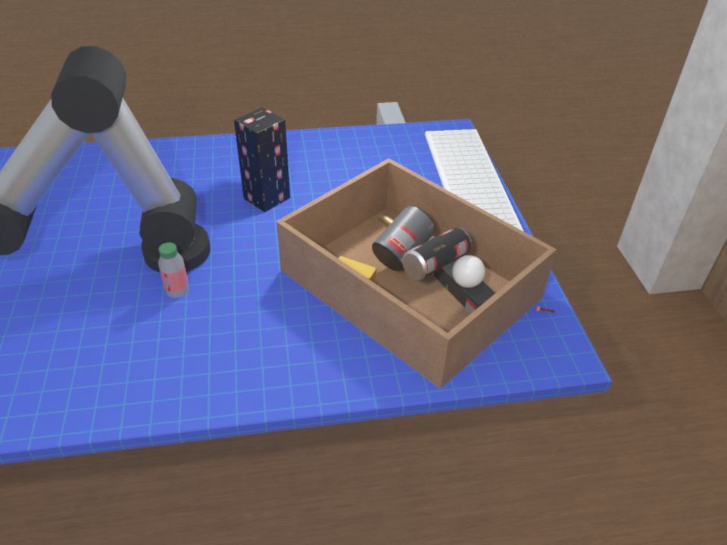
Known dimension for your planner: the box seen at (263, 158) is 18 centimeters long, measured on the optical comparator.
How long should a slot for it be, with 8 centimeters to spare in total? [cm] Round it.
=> 26
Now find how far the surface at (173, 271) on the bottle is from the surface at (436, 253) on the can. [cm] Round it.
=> 40
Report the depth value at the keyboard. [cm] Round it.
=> 131
